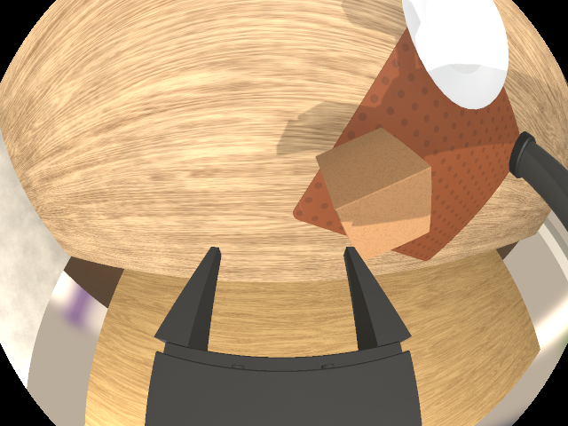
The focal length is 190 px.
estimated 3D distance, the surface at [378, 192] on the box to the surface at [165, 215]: 246 mm
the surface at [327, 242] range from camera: 267 mm
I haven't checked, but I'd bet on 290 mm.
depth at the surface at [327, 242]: 267 mm
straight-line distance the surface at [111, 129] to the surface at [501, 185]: 608 mm
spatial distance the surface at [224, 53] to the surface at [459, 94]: 222 mm
